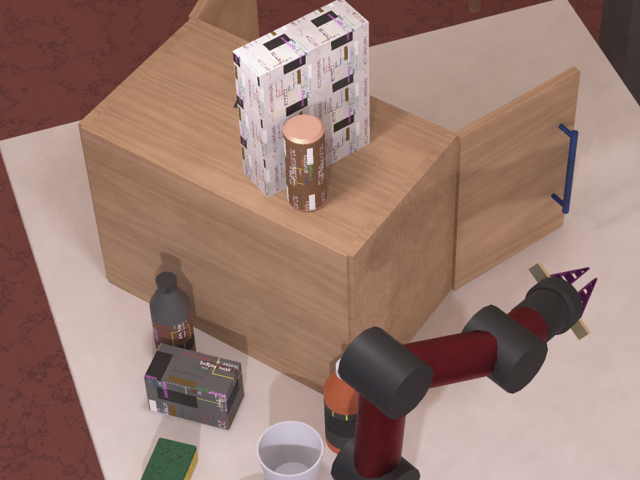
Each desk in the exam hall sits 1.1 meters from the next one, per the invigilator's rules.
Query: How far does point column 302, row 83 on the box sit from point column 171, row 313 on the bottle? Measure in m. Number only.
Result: 0.43
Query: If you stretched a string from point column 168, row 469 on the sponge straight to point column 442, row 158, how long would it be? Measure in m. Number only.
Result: 0.57
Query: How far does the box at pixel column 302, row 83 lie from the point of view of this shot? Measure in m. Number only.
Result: 2.21
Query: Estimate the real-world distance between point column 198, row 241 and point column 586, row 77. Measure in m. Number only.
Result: 0.85
